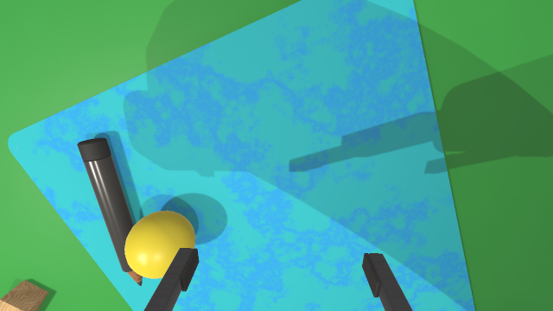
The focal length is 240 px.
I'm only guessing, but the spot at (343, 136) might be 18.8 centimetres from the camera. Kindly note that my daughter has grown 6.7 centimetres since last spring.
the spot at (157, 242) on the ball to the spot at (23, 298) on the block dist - 18.4 centimetres
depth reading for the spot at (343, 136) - 18.4 centimetres
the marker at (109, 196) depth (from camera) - 18.4 centimetres
